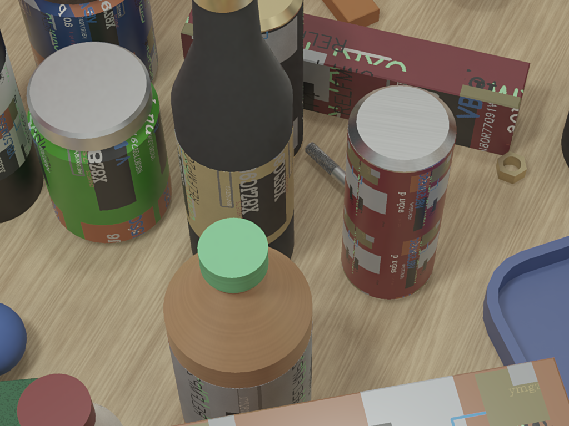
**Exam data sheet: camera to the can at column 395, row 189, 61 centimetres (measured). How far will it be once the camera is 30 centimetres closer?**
That would be 31 centimetres.

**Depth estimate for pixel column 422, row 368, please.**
The camera is 68.3 centimetres from pixel column 422, row 368.

